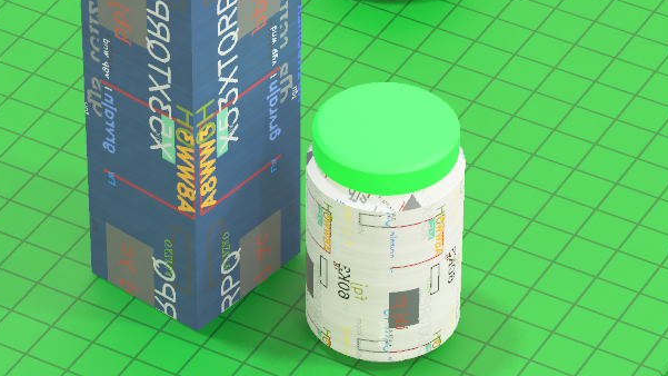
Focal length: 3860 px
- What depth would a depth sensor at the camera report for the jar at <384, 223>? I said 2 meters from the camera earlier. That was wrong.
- 1.61 meters
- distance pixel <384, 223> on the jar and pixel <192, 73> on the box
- 0.1 meters
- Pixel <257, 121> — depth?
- 1.65 meters
